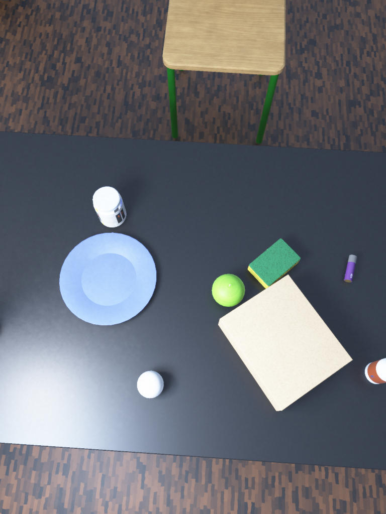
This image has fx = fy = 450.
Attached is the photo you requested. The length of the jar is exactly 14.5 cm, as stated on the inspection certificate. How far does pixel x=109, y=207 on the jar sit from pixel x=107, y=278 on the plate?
23.5 cm
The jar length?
14.5 cm end to end.
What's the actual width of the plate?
30.9 cm
